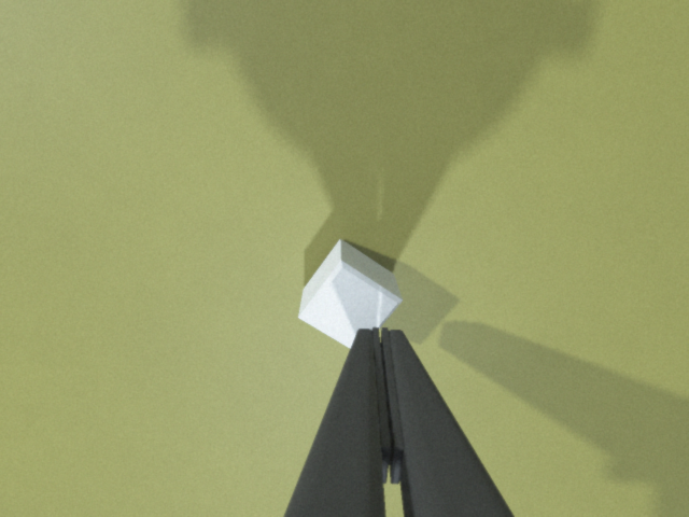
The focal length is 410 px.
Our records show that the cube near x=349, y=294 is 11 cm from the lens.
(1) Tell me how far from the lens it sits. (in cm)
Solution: 11 cm
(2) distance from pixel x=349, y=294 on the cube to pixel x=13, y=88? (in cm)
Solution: approximately 10.6 cm
